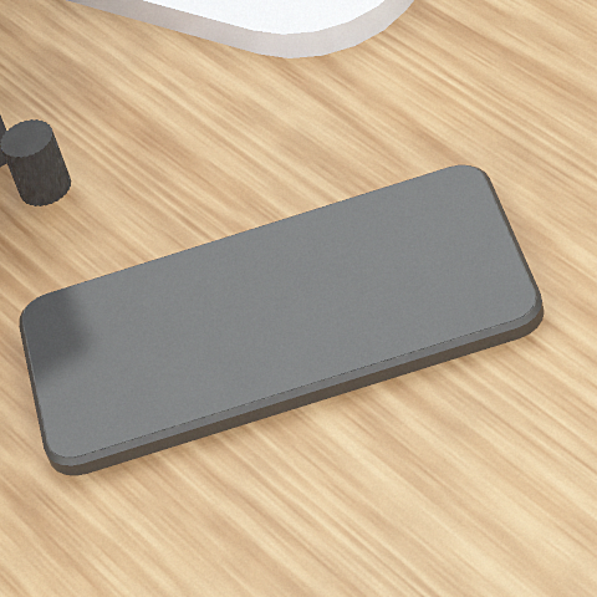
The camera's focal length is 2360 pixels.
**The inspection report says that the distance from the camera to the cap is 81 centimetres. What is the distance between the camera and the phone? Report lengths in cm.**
75 centimetres

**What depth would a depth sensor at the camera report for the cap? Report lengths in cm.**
81 centimetres

